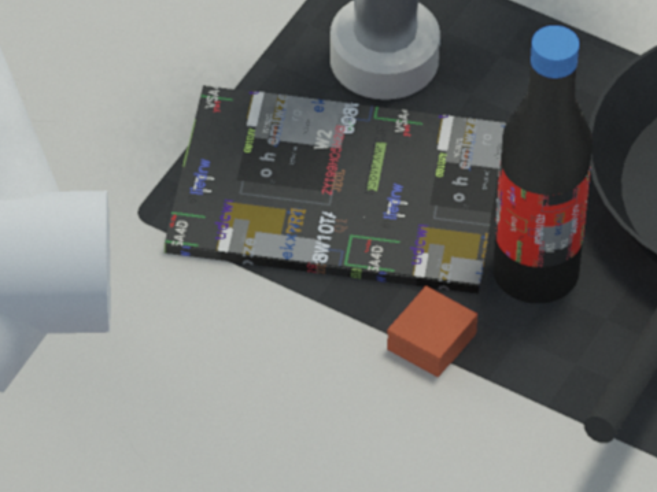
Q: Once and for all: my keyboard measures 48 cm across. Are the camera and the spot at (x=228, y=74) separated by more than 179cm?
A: yes
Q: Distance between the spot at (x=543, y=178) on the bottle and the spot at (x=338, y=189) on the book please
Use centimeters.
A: 20cm
